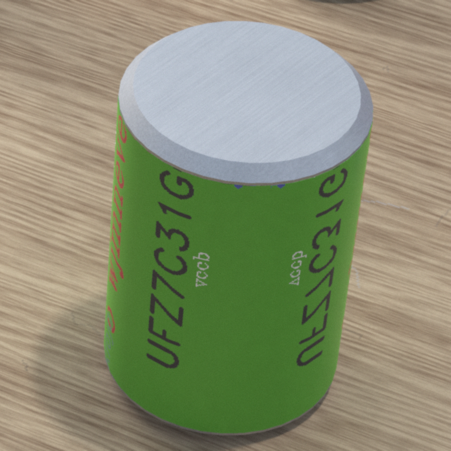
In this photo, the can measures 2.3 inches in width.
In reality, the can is 2.3 inches wide.
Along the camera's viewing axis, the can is 22 inches out.
